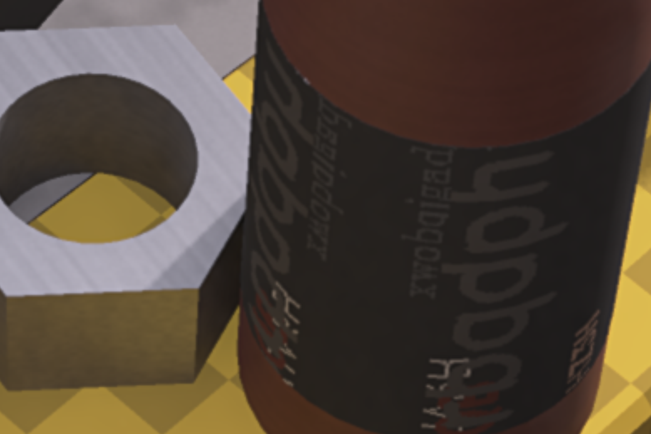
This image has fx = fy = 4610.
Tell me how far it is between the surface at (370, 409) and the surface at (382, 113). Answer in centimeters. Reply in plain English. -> Straight-line distance, the surface at (370, 409) to the surface at (382, 113): 5.5 centimetres.
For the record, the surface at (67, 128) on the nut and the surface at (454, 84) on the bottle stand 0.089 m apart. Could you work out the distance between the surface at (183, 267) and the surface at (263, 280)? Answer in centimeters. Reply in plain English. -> The segment joining the surface at (183, 267) and the surface at (263, 280) has a length of 1.3 centimetres.
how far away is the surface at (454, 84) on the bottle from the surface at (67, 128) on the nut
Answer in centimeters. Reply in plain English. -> Straight-line distance, the surface at (67, 128) on the nut to the surface at (454, 84) on the bottle: 8.9 centimetres.
